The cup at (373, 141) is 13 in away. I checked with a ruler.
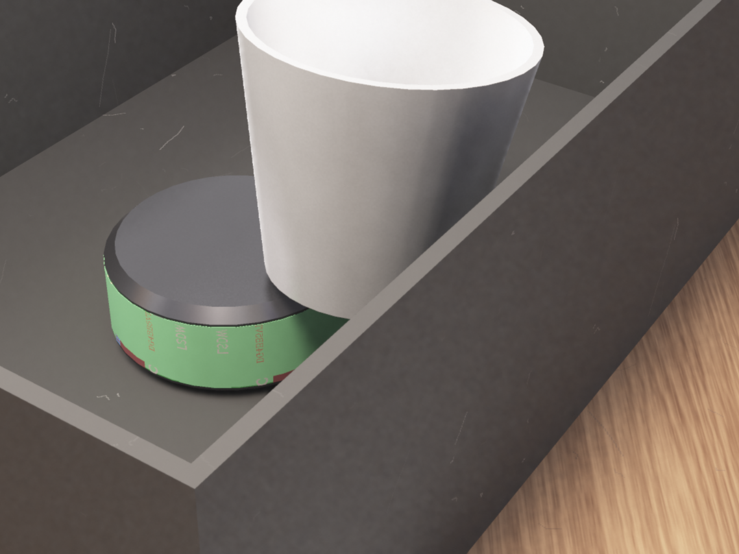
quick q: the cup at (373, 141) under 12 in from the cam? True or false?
False

